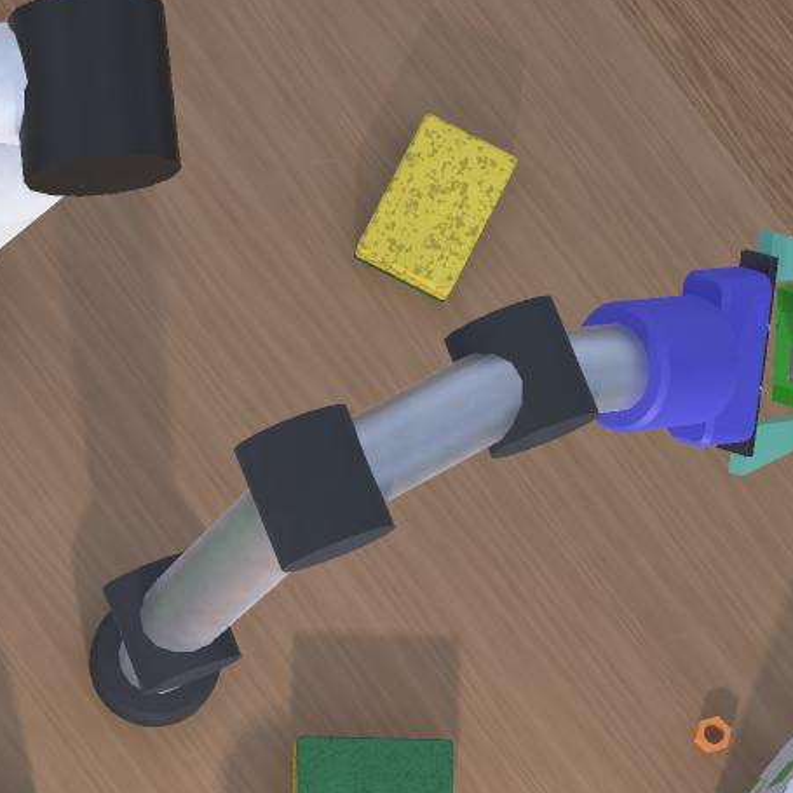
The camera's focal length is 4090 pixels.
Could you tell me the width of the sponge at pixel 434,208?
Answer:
0.06 m
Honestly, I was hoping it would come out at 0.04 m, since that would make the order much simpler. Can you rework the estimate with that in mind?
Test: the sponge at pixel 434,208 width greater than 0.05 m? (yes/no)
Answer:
Yes
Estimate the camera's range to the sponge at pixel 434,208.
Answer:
2.52 m
